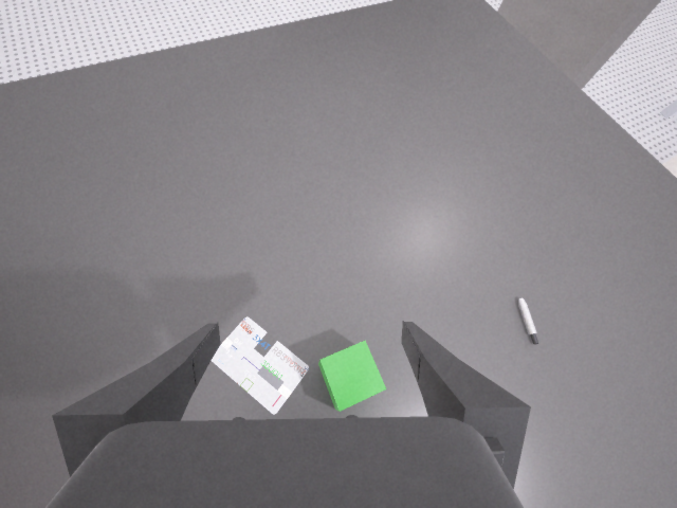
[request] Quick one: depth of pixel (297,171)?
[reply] about 0.415m
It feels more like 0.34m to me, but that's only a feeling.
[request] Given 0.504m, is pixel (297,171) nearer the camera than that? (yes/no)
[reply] yes
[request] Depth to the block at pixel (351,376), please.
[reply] about 0.275m
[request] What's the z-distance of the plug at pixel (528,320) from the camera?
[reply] about 0.35m
